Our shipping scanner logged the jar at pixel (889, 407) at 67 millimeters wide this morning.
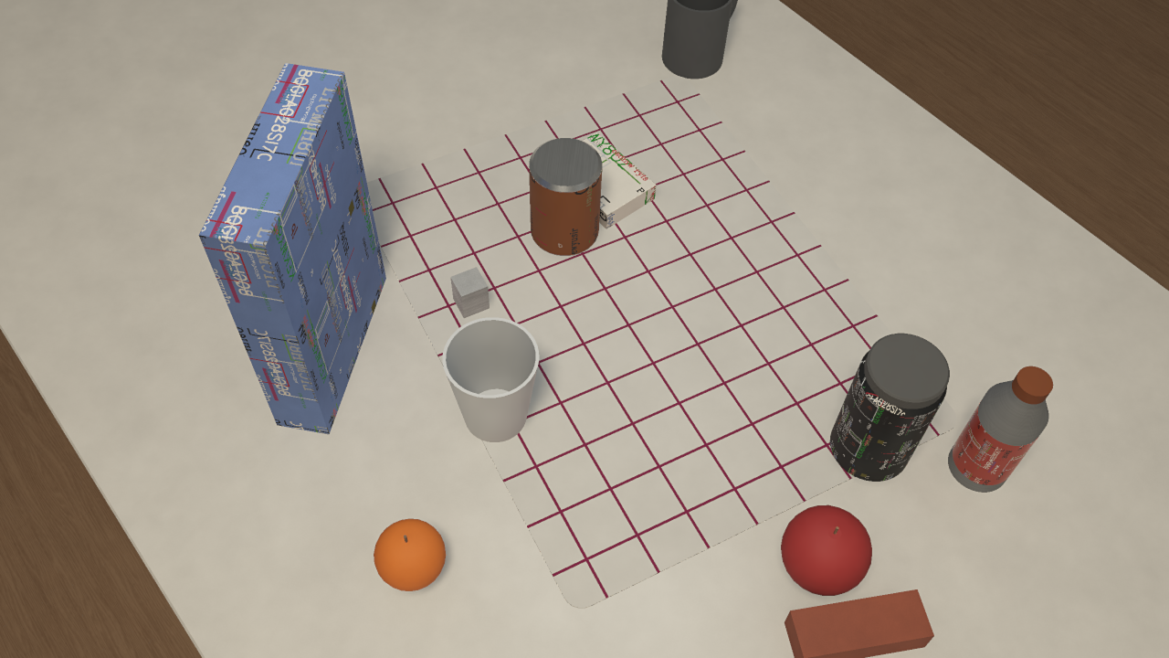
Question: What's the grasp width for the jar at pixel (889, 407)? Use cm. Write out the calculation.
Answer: True size ~ 6.7 cm (as stated)
Answer: 6.7 cm
